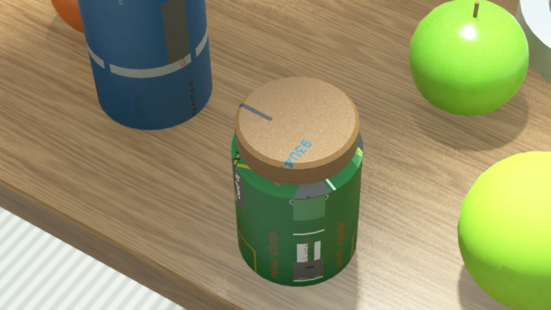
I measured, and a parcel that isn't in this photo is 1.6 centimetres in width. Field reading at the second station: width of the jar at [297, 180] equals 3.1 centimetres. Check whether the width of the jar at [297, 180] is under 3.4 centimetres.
yes
